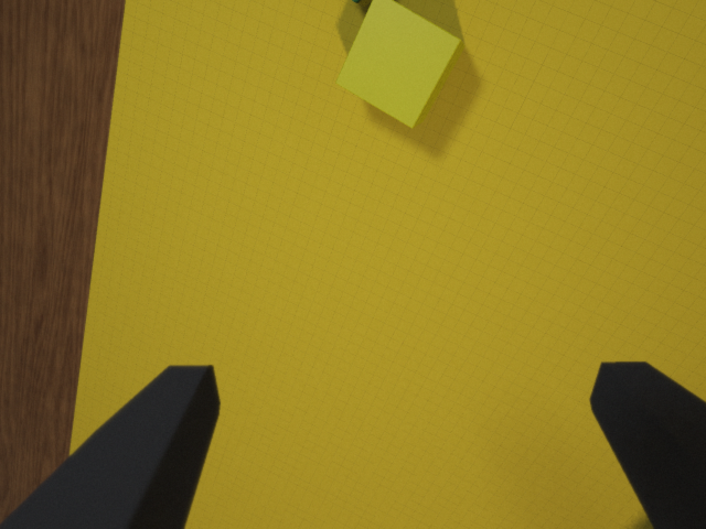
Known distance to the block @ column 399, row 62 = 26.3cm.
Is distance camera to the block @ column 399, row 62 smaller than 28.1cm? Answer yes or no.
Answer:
Yes.
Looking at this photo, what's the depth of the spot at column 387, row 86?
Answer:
26.9cm from the camera.
